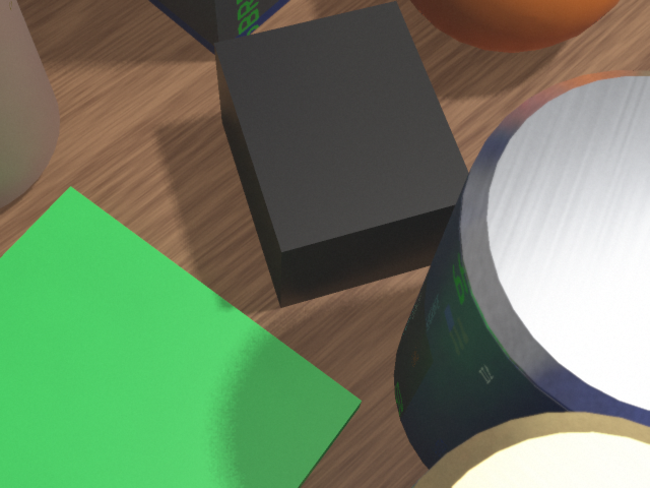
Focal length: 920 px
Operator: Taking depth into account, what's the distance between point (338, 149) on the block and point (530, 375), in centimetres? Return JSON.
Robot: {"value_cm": 10.5}
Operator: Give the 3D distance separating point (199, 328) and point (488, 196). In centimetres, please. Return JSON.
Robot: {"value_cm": 11.8}
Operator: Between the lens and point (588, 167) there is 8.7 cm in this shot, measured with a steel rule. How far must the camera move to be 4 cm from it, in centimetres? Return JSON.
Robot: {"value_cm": 4.7}
